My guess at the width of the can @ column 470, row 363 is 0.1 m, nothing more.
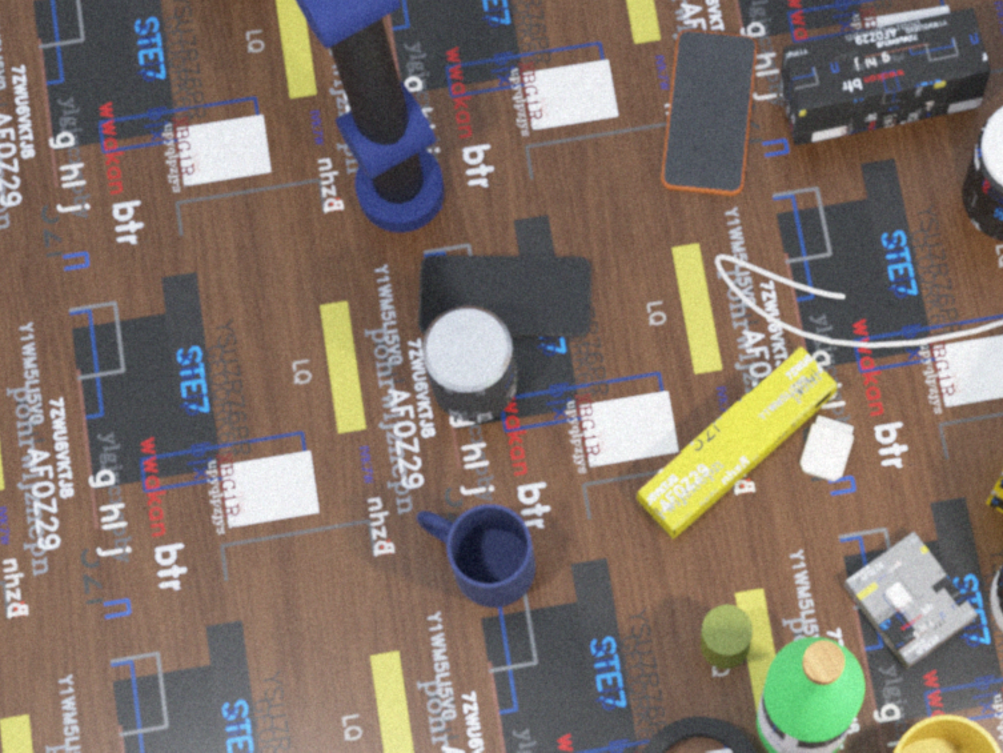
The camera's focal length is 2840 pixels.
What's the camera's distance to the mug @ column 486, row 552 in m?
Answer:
2.4 m
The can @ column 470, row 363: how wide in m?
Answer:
0.07 m
